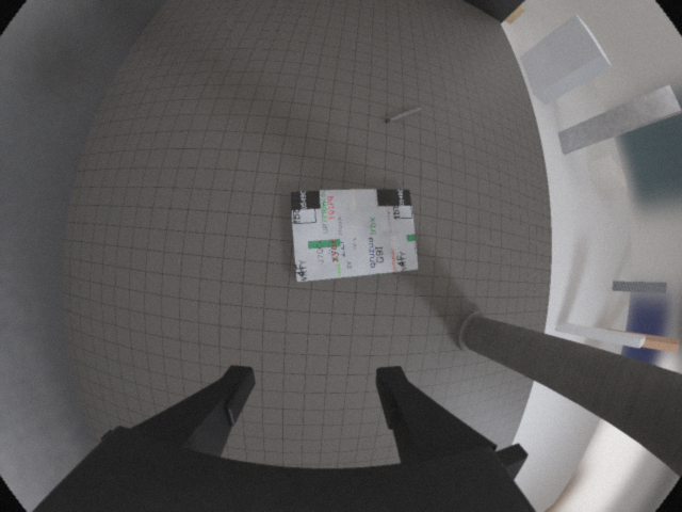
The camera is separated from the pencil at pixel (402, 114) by 43.5 cm.
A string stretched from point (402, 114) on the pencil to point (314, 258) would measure 33 cm.
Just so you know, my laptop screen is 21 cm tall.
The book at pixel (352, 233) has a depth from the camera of 39.9 cm.
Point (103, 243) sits 32 cm from the camera.
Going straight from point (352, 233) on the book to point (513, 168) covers 46.5 cm.
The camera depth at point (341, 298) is 40.7 cm.
